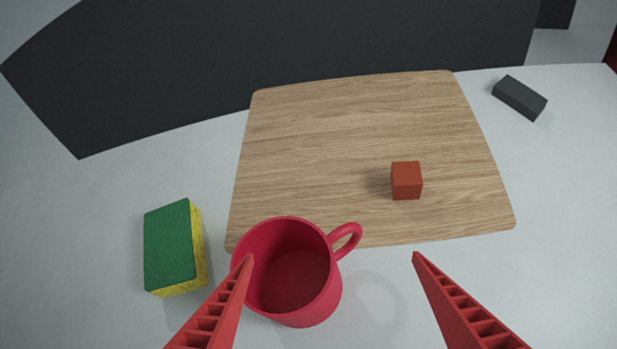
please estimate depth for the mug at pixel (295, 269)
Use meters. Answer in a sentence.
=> I'd estimate 0.31 m.
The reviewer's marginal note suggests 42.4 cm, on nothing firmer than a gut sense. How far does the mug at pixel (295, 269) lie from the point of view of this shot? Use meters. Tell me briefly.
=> Looks like 0.31 m.
